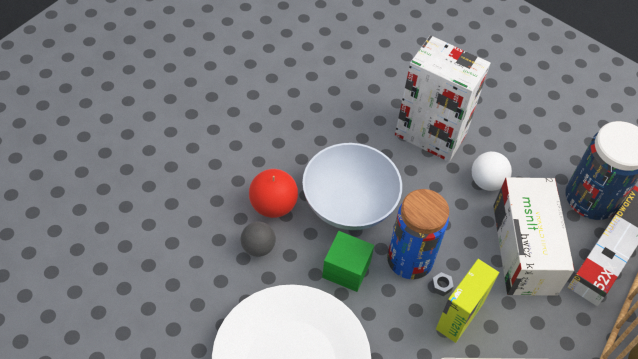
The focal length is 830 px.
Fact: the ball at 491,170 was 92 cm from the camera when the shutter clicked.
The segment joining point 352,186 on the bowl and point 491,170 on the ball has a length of 16 cm.
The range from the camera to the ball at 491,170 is 92 cm.
